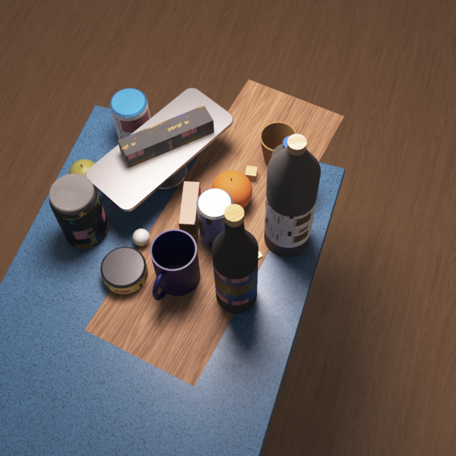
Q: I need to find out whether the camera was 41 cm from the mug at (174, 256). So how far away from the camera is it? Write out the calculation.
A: Real size ≈ 8.1 cm
Opposite edges: (153, 265), (198, 262)
Size in pixels = √((198 − 153)² + (265 − 262)²) = 45 px
Focal length ≈ 700 px
Depth = focal length × real size / size in pixels = 700 × 8.1 / 45 = 126.0 cm
